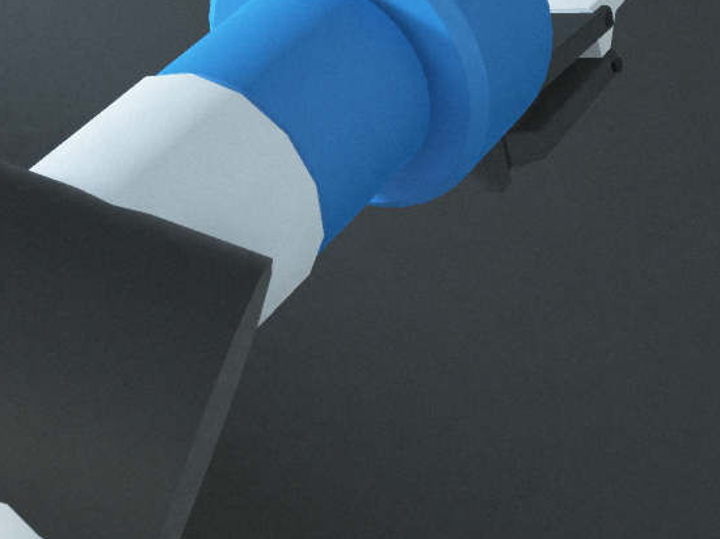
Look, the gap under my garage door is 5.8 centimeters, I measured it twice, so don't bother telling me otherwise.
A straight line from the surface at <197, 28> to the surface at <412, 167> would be 93.4 centimeters long.
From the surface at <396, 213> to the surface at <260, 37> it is 95.4 centimeters.
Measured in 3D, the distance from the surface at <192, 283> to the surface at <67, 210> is 2.8 centimeters.
